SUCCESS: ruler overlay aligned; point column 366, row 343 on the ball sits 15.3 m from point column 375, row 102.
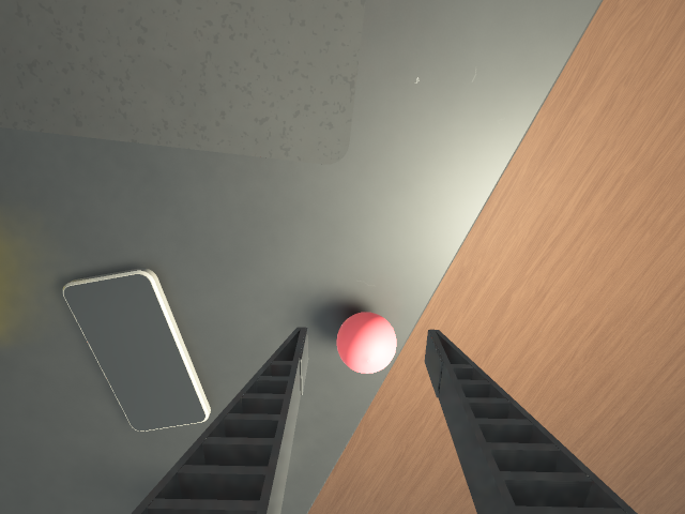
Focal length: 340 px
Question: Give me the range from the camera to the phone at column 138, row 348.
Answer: approx. 26.1 cm

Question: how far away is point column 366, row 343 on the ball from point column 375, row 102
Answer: 15.3 m can't be right. It looks like about 15.3 cm.

